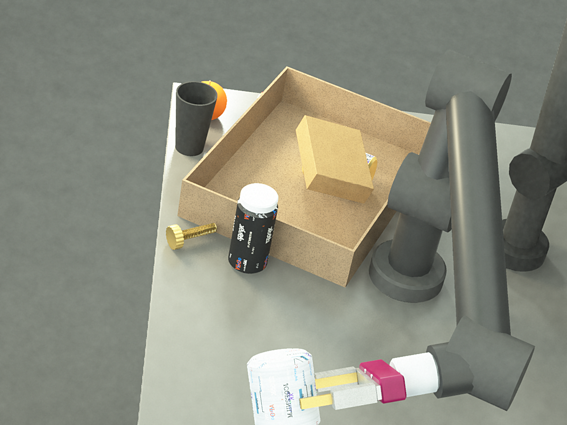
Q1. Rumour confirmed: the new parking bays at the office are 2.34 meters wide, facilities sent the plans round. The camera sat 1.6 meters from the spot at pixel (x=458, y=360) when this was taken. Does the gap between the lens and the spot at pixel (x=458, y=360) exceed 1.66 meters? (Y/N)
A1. N

